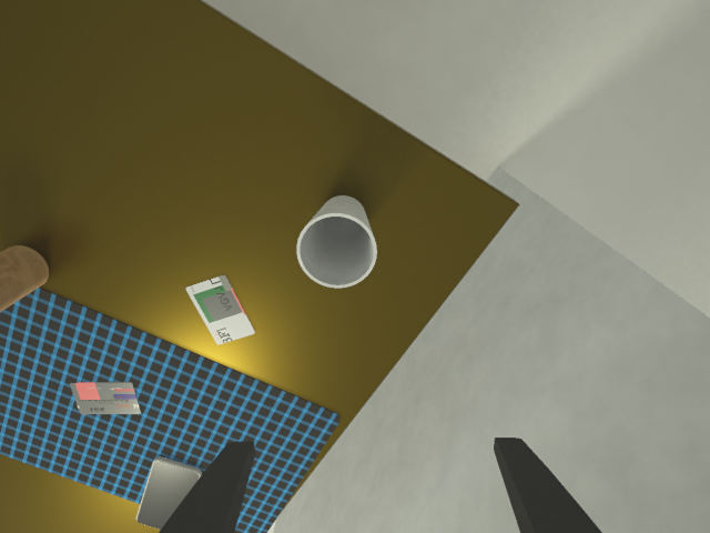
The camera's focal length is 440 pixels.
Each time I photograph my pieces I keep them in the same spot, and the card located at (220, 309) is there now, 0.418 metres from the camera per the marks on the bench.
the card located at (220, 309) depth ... 0.418 metres
